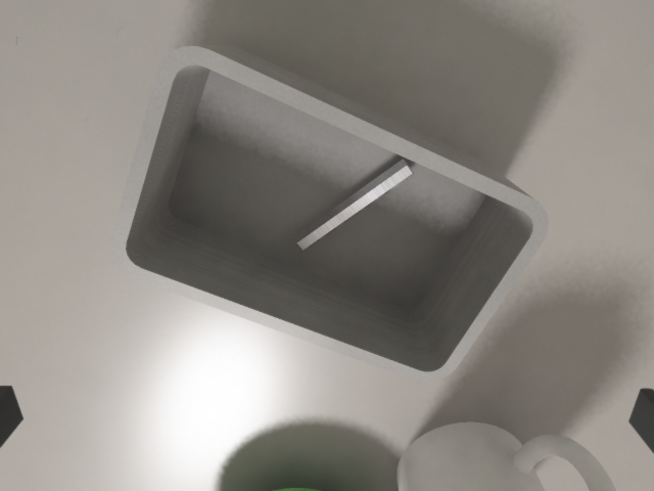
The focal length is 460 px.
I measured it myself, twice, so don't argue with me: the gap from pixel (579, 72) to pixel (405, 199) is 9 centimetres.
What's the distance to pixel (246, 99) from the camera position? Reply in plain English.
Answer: The depth of pixel (246, 99) is 20 centimetres.
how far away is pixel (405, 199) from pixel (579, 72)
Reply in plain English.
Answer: The vector from pixel (579, 72) to pixel (405, 199) has a length of 9 centimetres.
